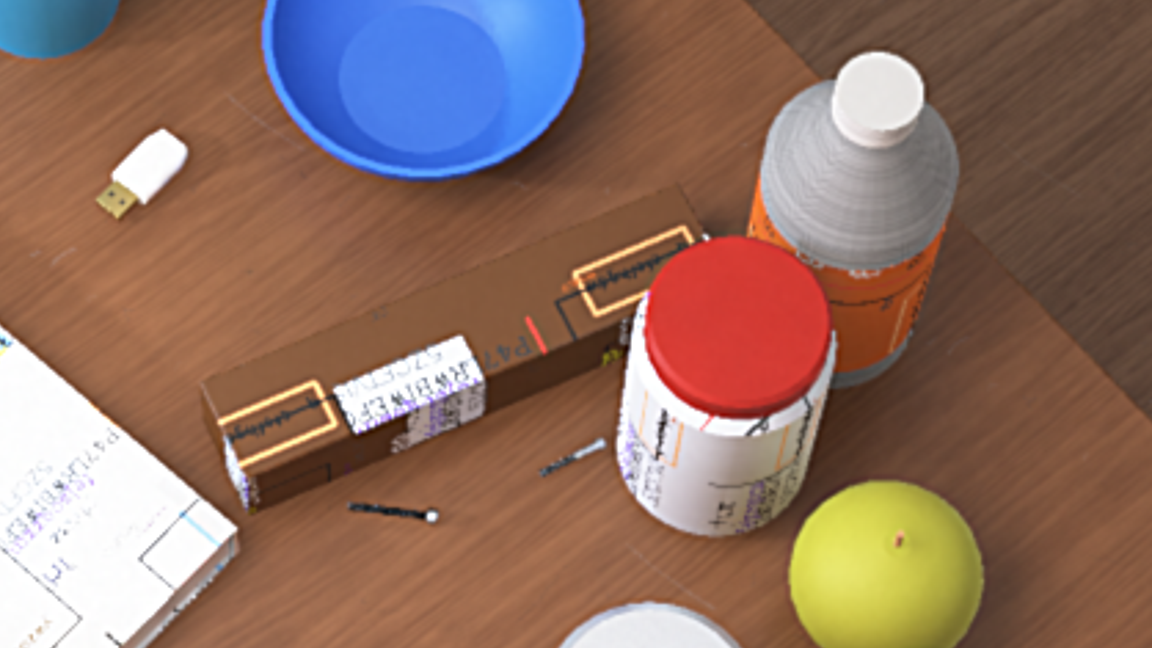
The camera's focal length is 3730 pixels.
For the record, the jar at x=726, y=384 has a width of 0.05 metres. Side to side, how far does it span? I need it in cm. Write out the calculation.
Actual size = 5.0 cm (from the question)
So the width is 5.0 cm.
